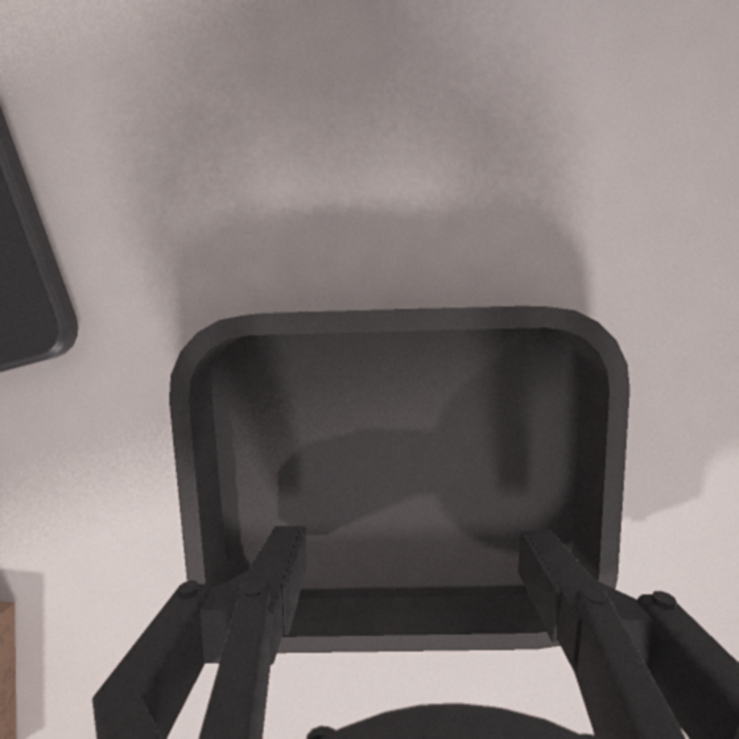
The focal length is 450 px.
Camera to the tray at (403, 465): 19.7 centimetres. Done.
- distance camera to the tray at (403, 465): 19.7 centimetres
